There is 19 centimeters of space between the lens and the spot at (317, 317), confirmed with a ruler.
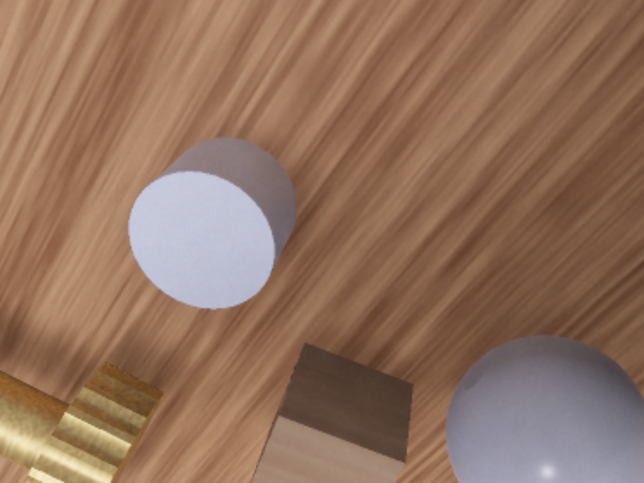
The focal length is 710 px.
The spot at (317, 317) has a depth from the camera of 19 centimeters.
